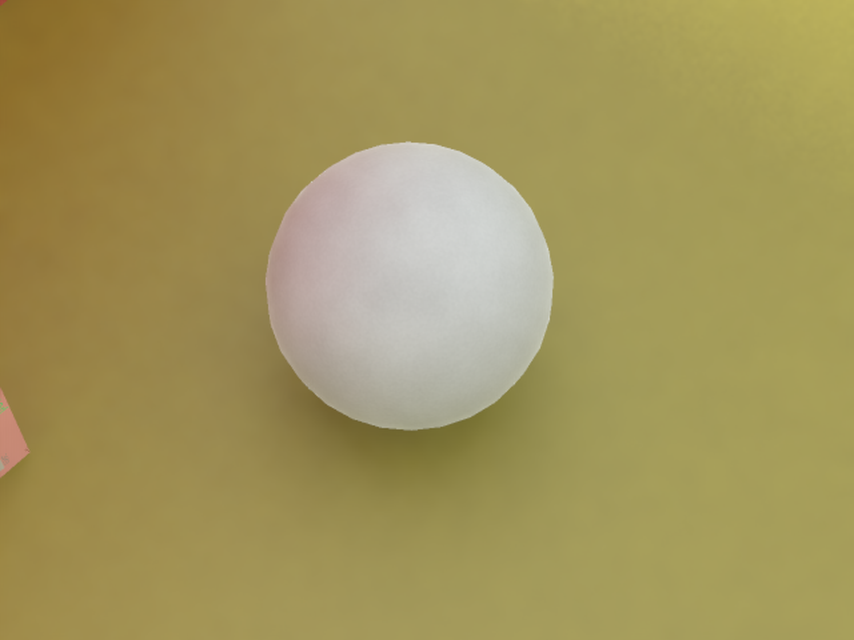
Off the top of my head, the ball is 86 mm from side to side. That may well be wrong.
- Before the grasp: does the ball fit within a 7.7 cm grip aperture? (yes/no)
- yes
